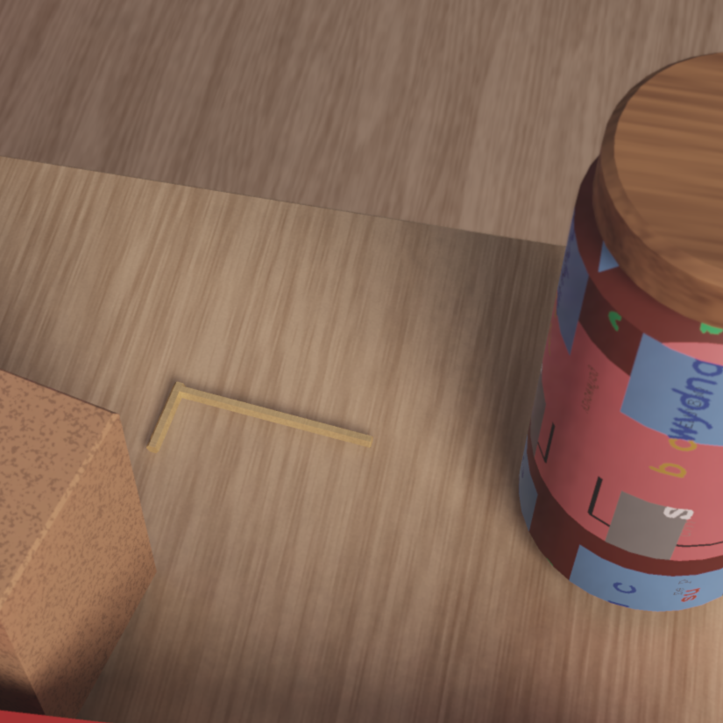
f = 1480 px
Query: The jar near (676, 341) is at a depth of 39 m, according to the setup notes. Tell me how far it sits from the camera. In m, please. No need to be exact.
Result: 39 m can't be right. It looks like about 0.26 m.
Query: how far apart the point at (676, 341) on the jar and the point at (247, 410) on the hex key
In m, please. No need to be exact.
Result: 0.15 m
